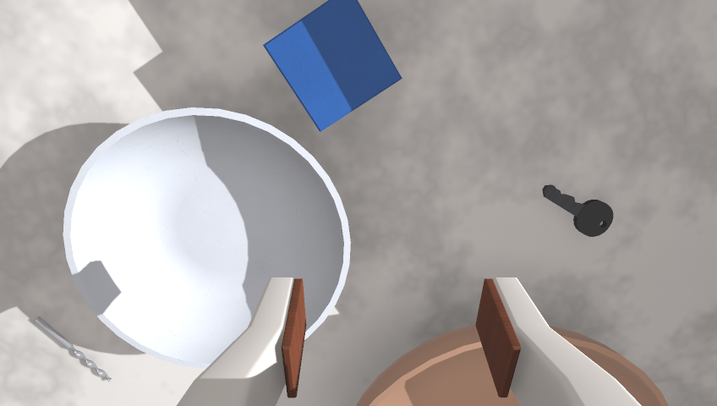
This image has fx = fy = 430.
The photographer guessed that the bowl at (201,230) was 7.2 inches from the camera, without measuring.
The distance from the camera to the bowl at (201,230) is 8.5 inches.
